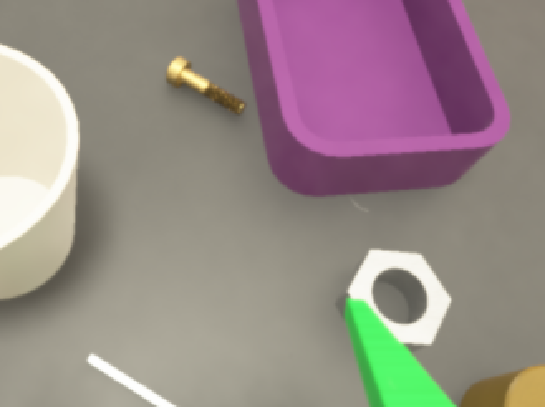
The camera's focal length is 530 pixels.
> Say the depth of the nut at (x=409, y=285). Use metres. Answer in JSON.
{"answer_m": 0.239}
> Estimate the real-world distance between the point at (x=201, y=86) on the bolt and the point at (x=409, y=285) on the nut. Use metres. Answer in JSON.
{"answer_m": 0.139}
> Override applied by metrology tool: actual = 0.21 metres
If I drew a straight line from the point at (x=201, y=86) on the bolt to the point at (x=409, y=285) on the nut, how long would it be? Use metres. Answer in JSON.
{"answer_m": 0.21}
